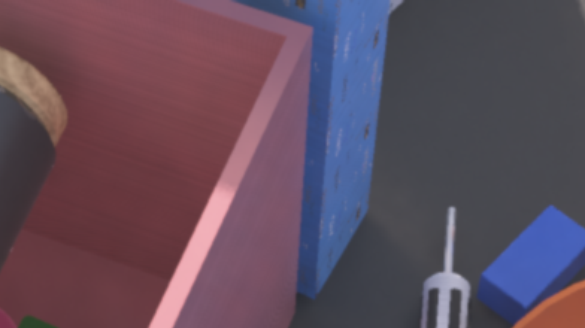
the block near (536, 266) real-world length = 5.5 cm.
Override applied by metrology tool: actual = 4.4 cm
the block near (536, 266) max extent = 4.4 cm.
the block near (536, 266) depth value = 88.1 cm.
